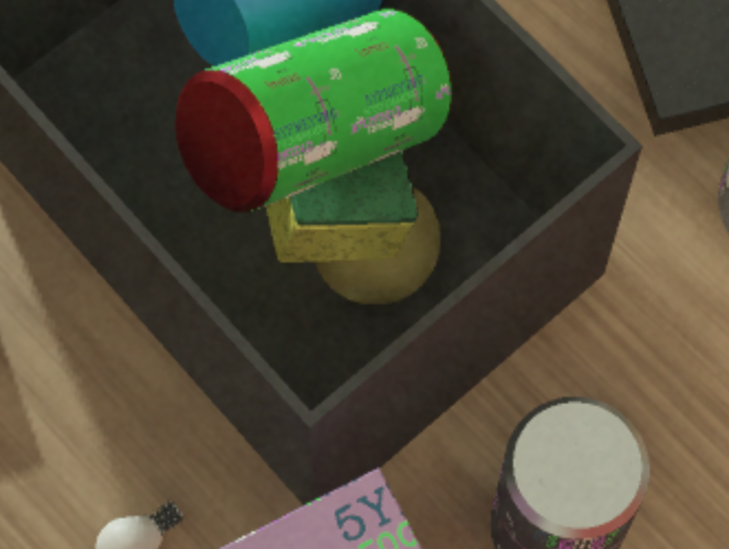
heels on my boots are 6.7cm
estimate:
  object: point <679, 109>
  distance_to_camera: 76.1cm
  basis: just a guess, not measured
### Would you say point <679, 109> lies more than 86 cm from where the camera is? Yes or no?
Yes.

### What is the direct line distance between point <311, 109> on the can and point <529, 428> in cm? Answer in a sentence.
From point <311, 109> on the can to point <529, 428> it is 17.7 cm.

